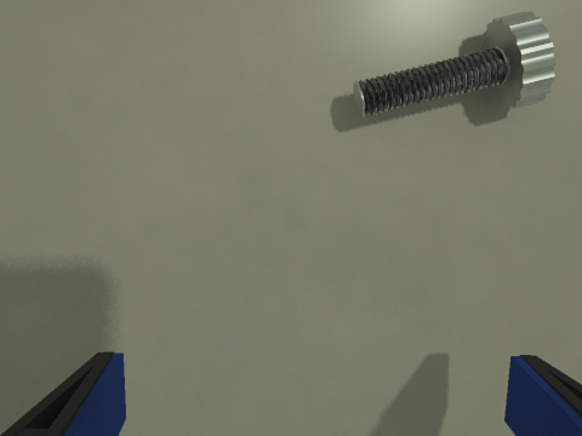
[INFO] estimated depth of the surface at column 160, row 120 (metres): 0.128
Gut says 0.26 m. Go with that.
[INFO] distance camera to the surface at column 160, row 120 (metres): 0.128
